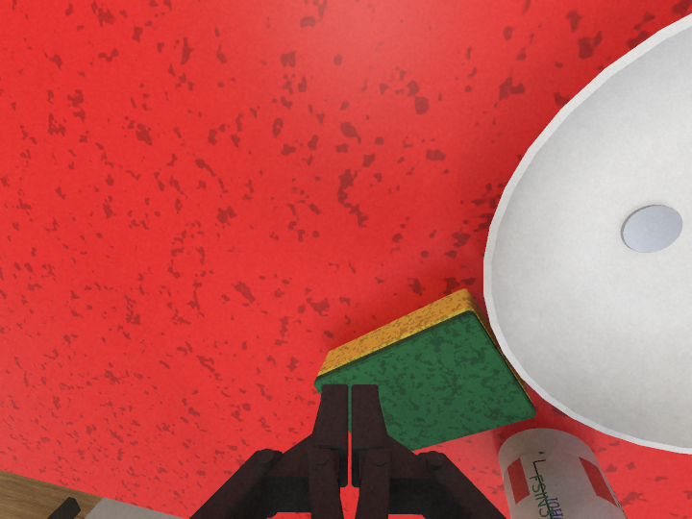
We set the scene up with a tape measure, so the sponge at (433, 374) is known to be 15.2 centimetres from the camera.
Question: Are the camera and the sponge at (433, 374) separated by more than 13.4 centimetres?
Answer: yes

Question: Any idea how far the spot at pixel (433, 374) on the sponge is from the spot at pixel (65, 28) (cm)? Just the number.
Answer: 26.2

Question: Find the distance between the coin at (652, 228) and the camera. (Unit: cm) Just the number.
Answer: 13.1

